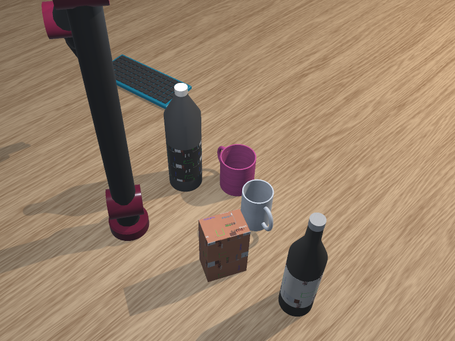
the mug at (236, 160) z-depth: 129 cm
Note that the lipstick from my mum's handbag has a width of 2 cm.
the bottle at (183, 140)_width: 8 cm
